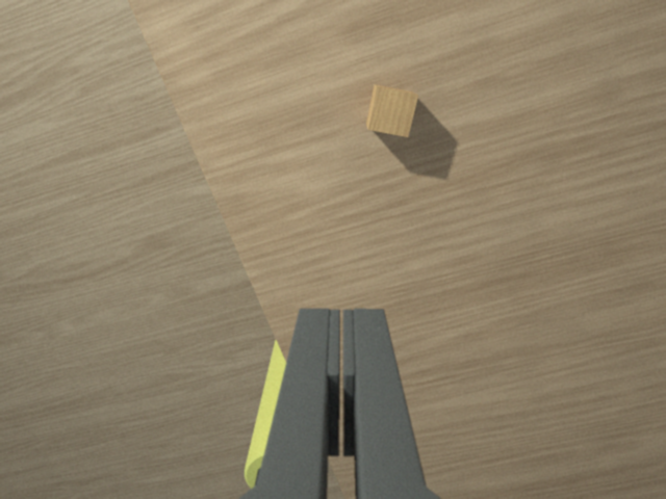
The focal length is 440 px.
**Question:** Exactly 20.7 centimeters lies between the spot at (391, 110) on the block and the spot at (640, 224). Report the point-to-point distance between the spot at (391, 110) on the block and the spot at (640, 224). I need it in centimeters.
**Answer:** 20.7

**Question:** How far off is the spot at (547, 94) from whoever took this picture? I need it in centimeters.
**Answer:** 28.6

